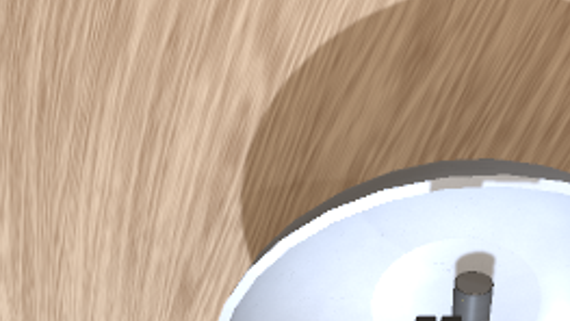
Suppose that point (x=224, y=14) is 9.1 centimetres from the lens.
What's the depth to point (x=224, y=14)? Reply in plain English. Seen from the camera, point (x=224, y=14) lies at a depth of 9.1 centimetres.
